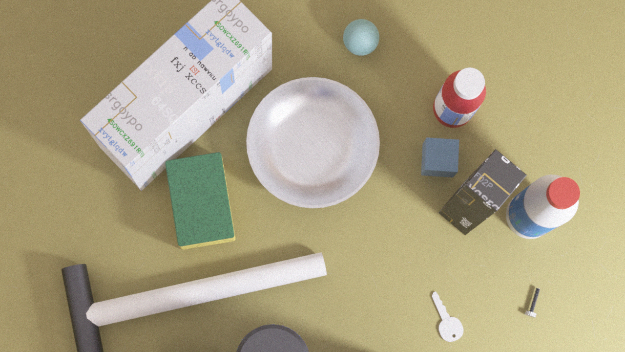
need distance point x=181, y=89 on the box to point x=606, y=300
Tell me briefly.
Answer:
About 514 millimeters, straight-line.
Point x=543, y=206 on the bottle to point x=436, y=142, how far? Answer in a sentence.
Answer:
It comes to 159 millimeters.
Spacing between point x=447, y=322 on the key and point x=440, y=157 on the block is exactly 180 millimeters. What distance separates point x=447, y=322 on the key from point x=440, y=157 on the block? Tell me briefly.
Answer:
180 millimeters
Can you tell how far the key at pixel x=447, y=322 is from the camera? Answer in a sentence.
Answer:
The depth is 1334 millimeters.
